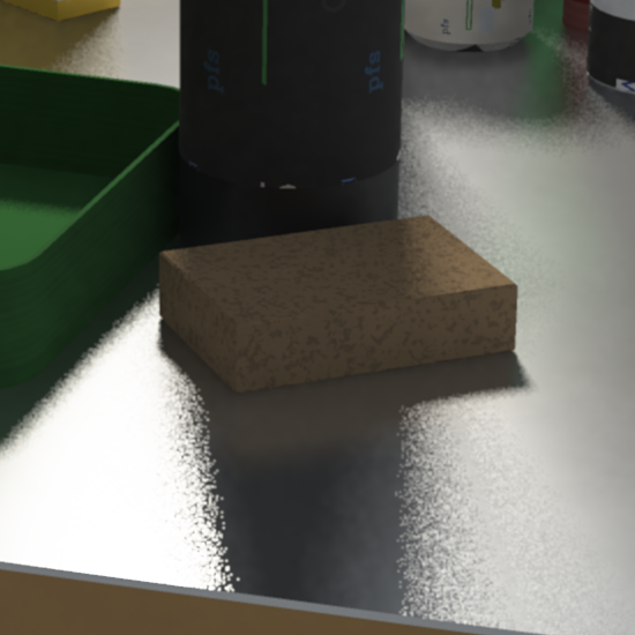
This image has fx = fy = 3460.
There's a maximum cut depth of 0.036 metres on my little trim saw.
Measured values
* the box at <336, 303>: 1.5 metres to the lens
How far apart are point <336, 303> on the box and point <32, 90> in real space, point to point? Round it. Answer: 0.3 metres
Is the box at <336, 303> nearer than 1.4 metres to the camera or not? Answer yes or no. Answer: No
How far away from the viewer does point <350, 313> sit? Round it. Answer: 1.5 metres
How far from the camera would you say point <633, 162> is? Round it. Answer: 1.8 metres
